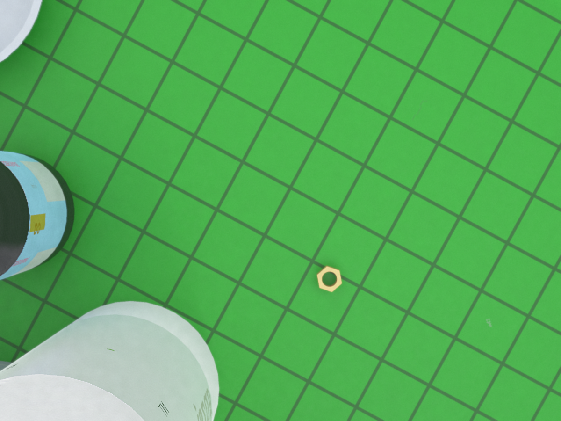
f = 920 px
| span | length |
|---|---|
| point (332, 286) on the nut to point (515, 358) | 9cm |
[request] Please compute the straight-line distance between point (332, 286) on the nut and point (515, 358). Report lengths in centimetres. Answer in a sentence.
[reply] That's given as 9 centimeters.
